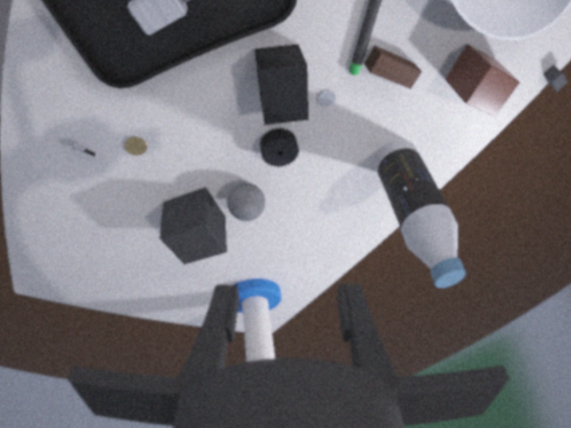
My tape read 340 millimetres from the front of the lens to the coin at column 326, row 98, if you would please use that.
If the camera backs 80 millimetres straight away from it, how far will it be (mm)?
420

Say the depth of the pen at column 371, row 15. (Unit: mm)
271

